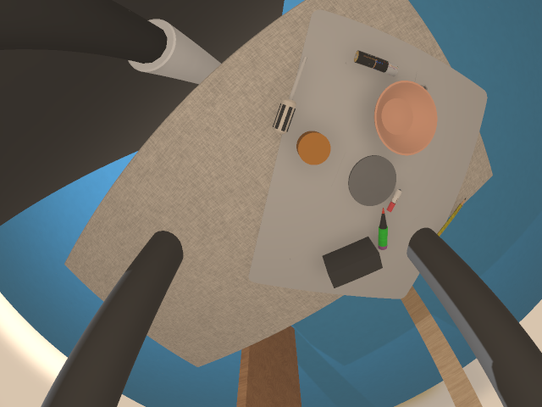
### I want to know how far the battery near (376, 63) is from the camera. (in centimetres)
31.2

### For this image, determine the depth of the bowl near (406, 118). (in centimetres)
35.9

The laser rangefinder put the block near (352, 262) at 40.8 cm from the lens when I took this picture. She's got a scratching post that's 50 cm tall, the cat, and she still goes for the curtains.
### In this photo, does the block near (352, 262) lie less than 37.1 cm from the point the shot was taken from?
No

